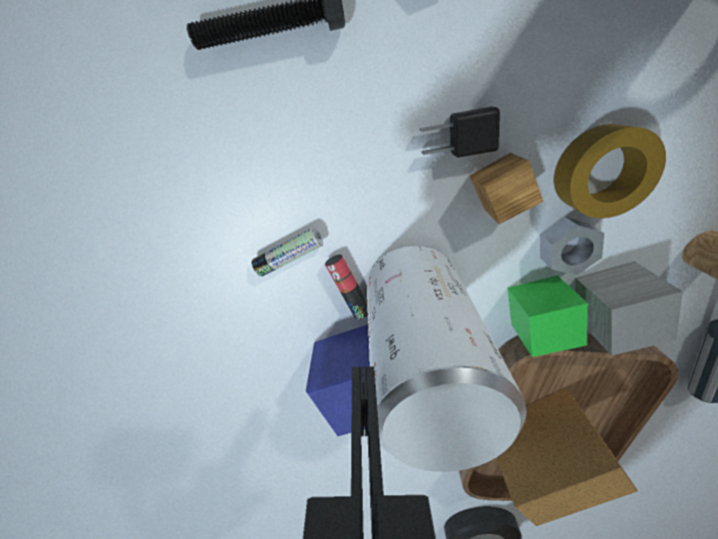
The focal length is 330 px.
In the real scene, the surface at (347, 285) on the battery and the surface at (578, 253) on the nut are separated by 0.161m, point to point.
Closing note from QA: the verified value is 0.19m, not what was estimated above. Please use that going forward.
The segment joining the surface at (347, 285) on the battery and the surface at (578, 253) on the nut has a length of 0.19m.
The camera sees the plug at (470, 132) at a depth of 0.217m.
